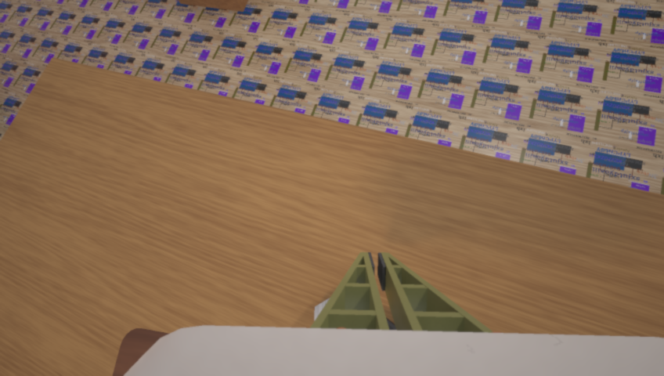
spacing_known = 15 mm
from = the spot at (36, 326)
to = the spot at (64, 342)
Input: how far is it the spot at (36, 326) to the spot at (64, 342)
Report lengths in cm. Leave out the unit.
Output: 1.5
